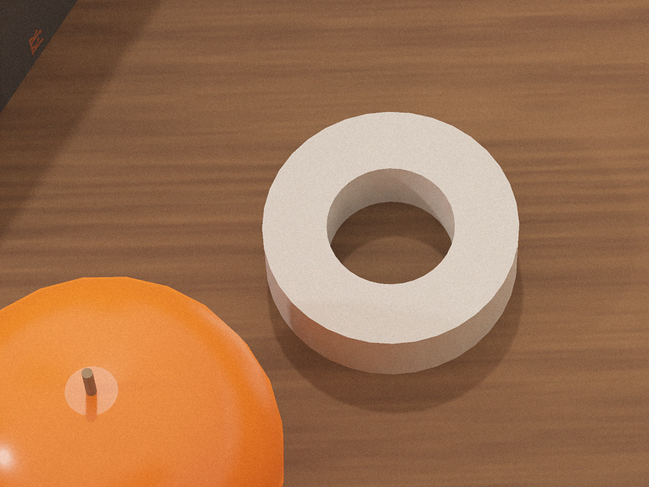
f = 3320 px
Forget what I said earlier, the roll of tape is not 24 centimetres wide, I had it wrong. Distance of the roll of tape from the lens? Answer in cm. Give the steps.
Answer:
Actual span ≈ 6.3 cm
Opposite edges: (265, 255), (518, 230)
Span in pixels = √((518 − 265)² + (255 − 230)²) = 254 px
Distance = focal length × actual span / span in pixels = 3320 × 6.3 / 254 = 82.3 cm
